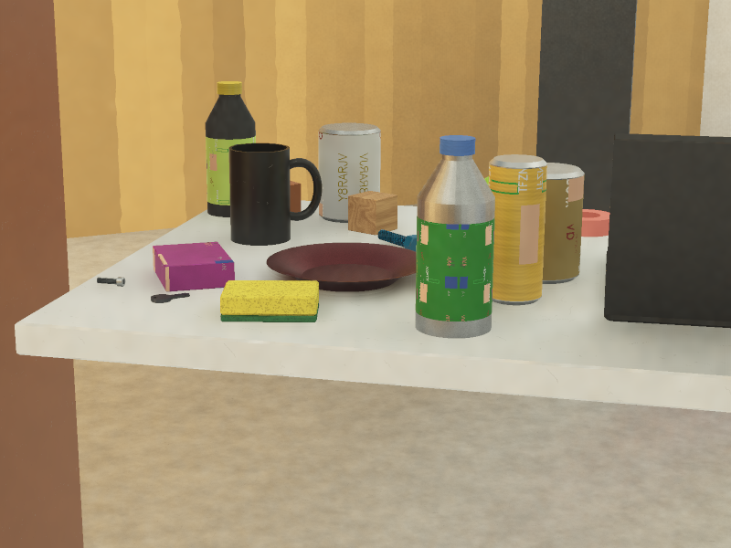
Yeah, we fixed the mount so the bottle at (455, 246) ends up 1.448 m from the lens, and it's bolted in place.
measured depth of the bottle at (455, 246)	1.448 m
